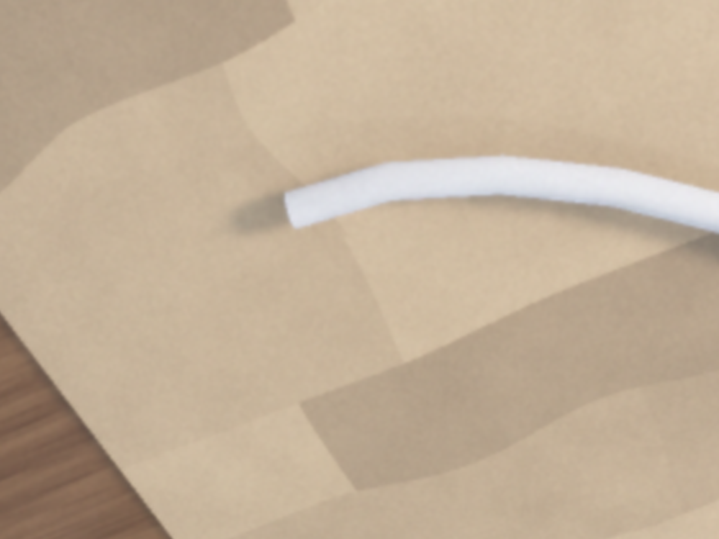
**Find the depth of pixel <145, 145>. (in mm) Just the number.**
170

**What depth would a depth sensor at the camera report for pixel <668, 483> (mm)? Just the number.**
201

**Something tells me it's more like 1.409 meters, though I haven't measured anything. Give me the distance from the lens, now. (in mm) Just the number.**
201

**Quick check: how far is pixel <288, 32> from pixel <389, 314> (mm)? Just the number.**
52

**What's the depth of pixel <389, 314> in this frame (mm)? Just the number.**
184

